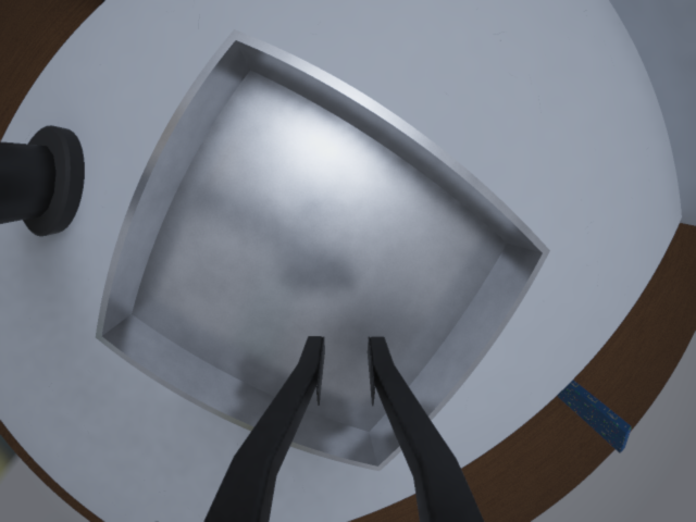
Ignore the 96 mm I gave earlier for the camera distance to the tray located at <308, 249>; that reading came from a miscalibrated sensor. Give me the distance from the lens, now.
The distance between the lens and the tray located at <308, 249> is 172 mm.
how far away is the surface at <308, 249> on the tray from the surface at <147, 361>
From the surface at <308, 249> on the tray to the surface at <147, 361> it is 131 mm.
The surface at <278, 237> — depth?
The camera sees the surface at <278, 237> at a depth of 168 mm.
